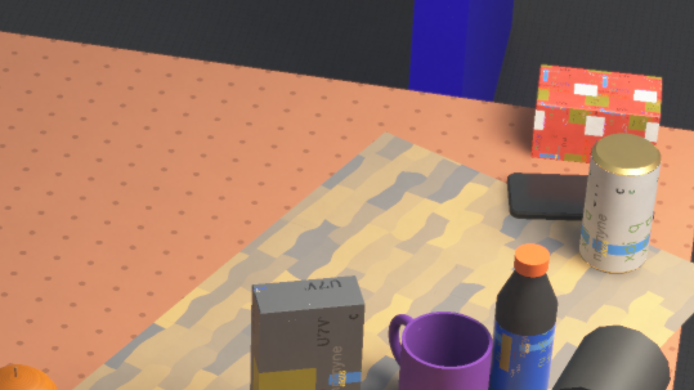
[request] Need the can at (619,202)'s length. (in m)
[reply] 0.13
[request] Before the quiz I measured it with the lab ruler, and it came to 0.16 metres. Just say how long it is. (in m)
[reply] 0.16
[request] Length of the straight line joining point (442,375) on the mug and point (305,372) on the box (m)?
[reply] 0.15
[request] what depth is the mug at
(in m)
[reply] 2.74
